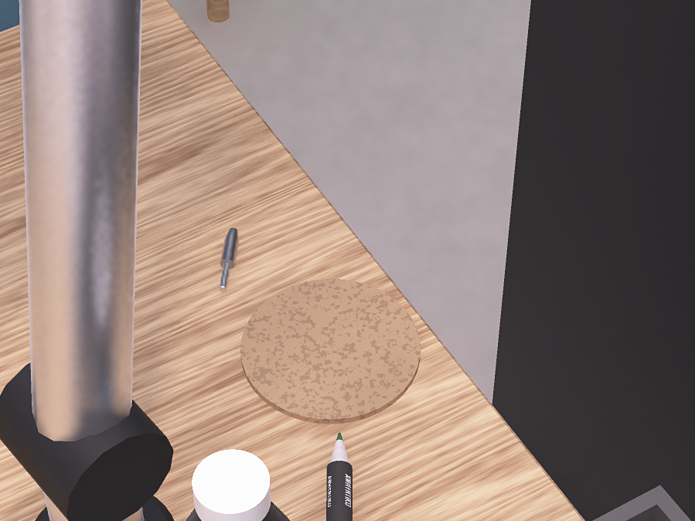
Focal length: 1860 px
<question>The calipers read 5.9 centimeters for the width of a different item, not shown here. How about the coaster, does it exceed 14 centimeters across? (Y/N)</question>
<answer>N</answer>
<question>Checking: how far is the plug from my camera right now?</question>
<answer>100.4 centimeters</answer>
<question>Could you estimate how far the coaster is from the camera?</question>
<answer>96.6 centimeters</answer>
